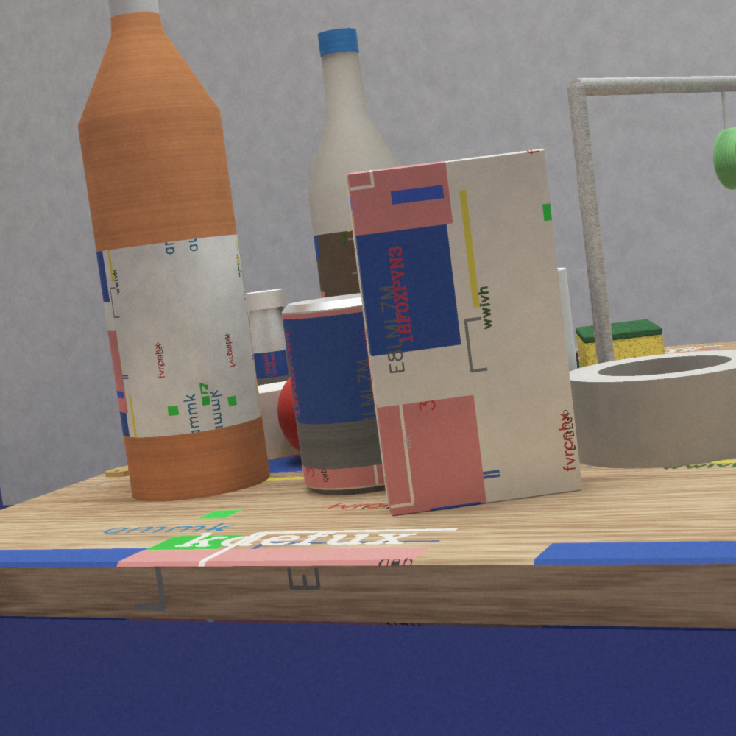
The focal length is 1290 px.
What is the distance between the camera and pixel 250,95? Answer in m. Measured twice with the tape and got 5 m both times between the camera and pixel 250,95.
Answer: The scene depth at pixel 250,95 is 5 m.
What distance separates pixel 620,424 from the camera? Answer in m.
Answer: Pixel 620,424 sits 0.712 m from the camera.
